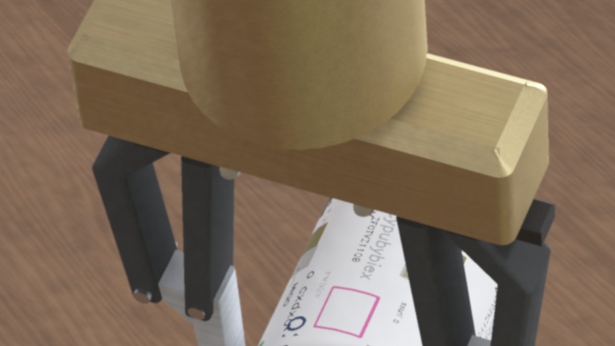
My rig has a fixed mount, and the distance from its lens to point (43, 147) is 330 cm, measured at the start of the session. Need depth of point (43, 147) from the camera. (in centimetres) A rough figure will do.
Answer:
330
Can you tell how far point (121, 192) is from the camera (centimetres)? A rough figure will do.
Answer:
74
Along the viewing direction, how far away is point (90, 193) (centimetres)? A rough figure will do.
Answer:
321
